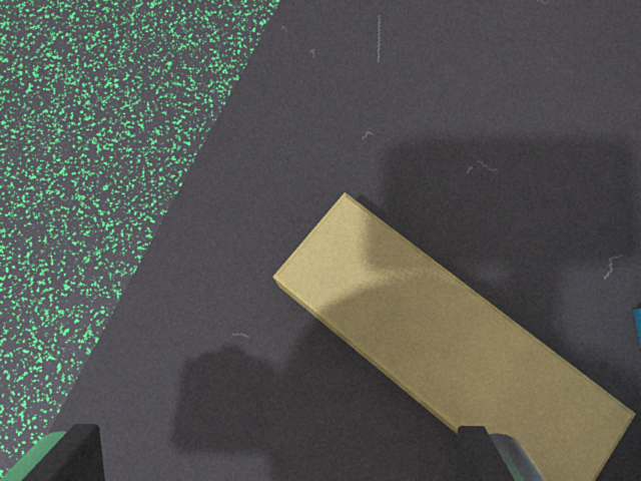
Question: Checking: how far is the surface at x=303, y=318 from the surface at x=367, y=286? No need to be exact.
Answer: 3 centimeters

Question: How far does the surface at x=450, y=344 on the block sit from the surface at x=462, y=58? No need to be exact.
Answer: 11 centimeters

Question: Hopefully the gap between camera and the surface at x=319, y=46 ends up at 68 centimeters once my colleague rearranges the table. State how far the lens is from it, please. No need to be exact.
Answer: 17 centimeters

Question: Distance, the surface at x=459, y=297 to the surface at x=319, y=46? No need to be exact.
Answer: 11 centimeters

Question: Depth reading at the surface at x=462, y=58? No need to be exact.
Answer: 17 centimeters

